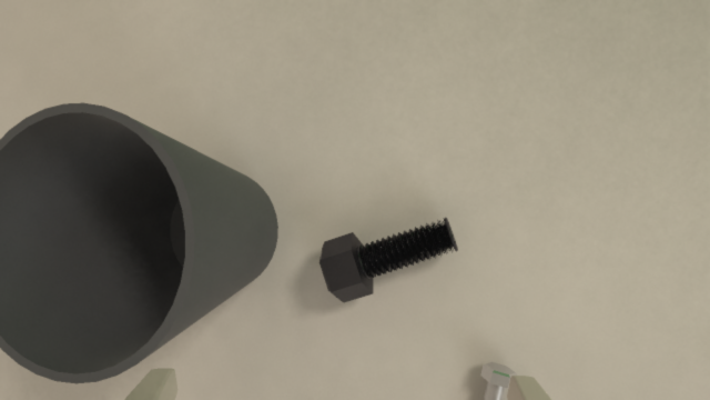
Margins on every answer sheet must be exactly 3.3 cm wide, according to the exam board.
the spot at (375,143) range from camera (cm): 21.7
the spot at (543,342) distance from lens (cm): 19.8
